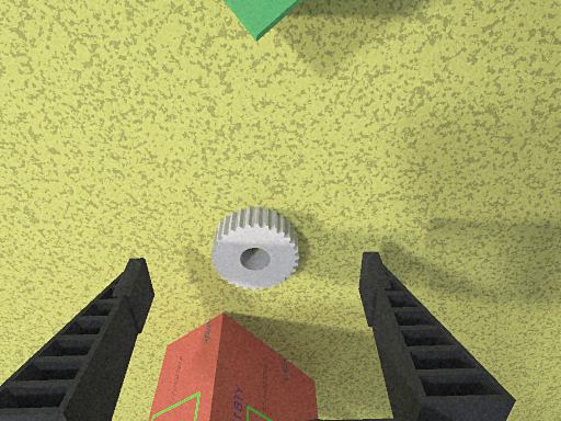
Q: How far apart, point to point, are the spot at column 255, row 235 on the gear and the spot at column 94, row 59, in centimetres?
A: 8.5
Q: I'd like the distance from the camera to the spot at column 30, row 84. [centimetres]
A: 13.9
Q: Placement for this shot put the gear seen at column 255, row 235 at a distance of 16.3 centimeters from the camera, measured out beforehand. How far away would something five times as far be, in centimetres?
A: 81.5
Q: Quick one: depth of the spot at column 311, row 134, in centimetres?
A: 15.2
